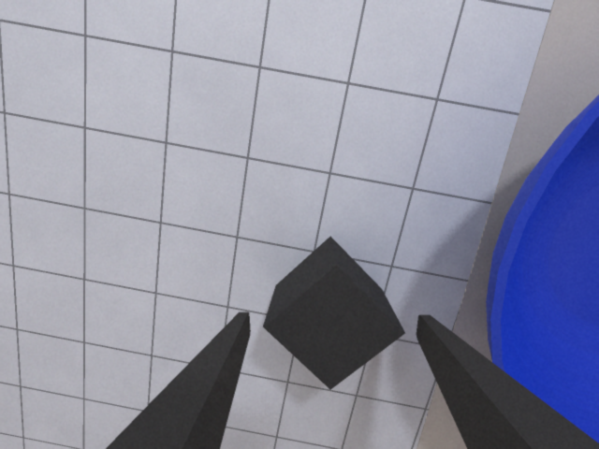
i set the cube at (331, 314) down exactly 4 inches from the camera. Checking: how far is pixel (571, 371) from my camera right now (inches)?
Roughly 5 inches.
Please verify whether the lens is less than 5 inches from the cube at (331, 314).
Yes.
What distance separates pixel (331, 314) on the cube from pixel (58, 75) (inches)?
Roughly 6 inches.
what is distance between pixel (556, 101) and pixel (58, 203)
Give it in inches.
Roughly 9 inches.
